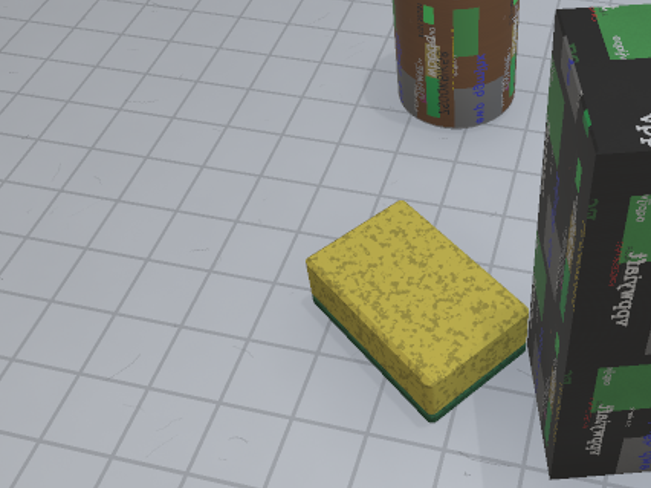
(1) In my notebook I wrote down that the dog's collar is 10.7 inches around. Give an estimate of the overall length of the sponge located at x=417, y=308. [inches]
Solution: The span of the sponge located at x=417, y=308 along its longest direction is 3.5 inches.
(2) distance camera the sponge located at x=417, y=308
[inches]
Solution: The scene depth at the sponge located at x=417, y=308 is 14.9 inches.
